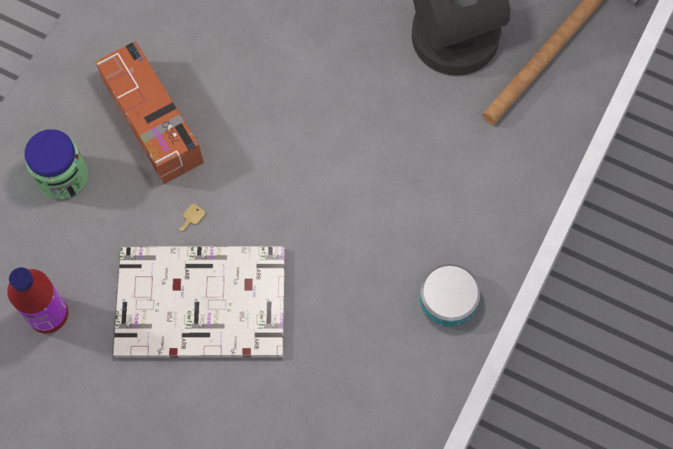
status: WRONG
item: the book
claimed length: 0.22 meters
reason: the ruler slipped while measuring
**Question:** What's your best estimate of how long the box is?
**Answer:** about 0.21 meters

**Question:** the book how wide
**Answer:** about 0.16 meters

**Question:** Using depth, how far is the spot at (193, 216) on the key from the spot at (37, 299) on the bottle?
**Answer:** about 0.28 meters

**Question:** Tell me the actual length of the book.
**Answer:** about 0.24 meters

